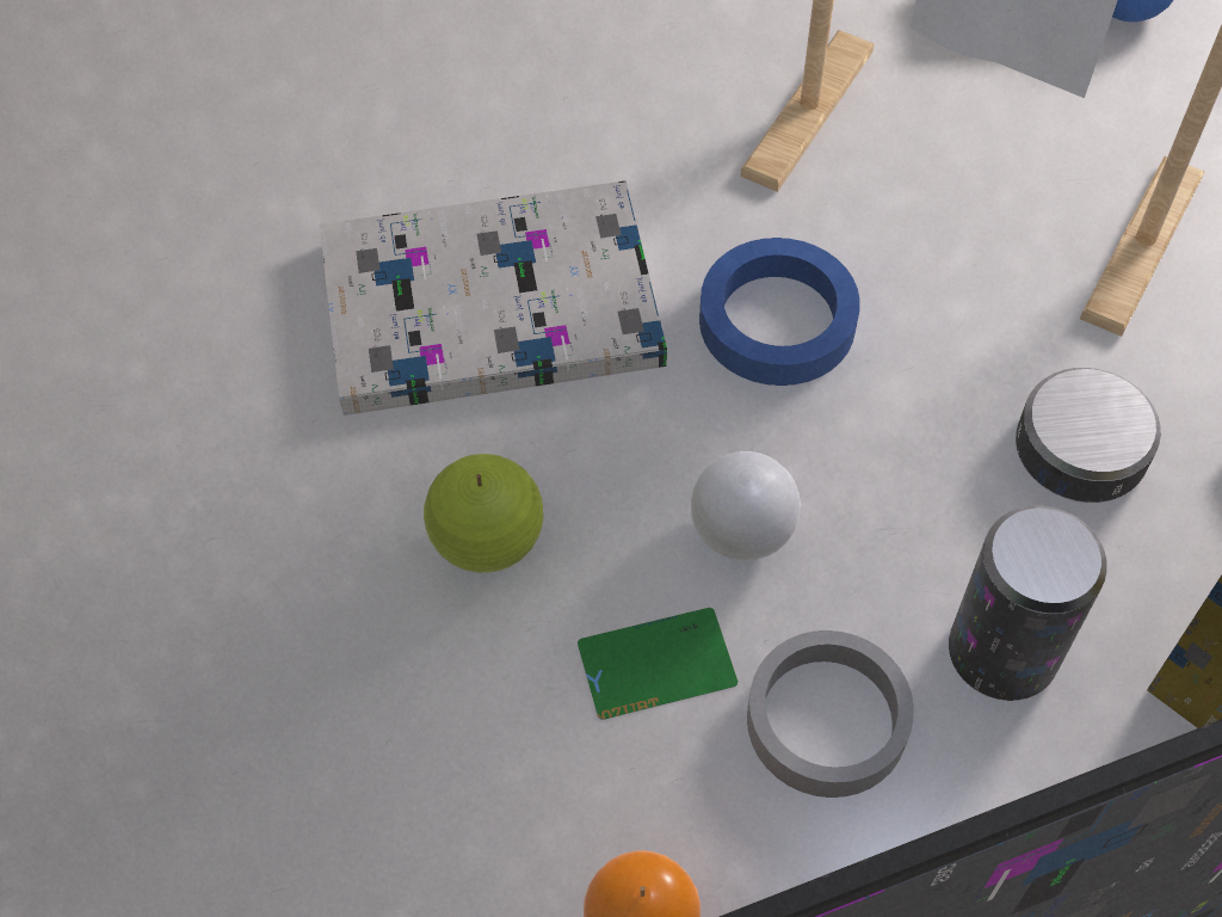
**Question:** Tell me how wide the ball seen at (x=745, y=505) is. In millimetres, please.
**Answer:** 65

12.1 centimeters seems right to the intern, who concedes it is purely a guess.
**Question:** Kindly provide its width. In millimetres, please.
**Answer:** 65

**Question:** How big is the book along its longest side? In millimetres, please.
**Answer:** 215

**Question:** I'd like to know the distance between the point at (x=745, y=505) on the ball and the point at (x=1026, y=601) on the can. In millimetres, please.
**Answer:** 179

